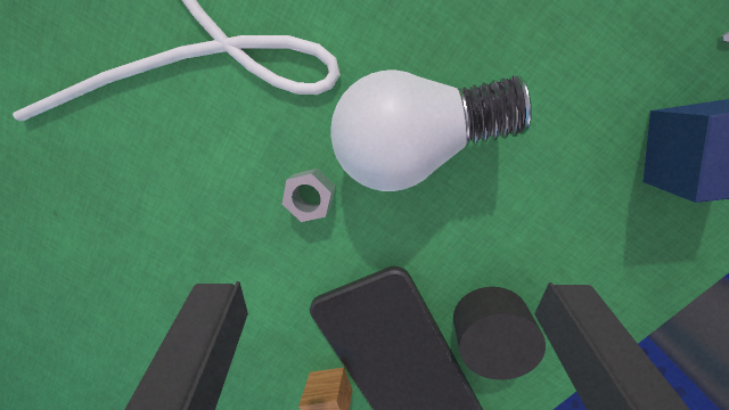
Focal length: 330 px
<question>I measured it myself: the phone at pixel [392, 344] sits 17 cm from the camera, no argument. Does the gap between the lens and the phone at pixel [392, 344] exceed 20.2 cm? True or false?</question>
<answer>False.</answer>
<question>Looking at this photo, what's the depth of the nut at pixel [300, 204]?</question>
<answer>15 cm.</answer>
